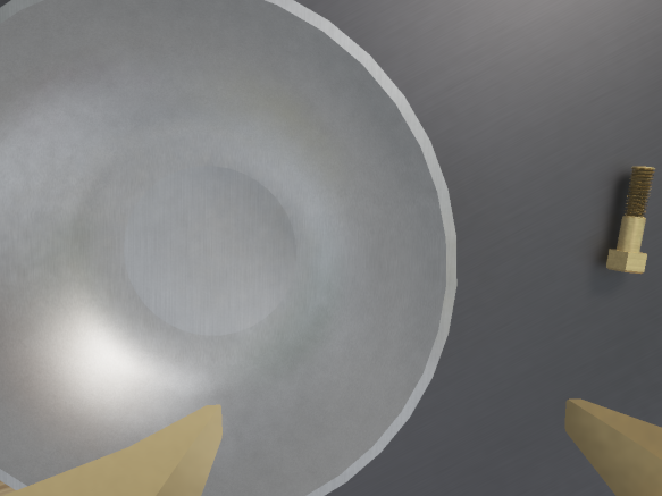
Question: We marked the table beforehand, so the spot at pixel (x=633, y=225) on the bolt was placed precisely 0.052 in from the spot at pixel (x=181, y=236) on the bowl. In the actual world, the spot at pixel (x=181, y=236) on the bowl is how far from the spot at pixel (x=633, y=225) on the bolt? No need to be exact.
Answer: 0.052 in can't be right. It looks like about 7 in.

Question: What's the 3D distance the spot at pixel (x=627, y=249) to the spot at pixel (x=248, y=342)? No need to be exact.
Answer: 6 in

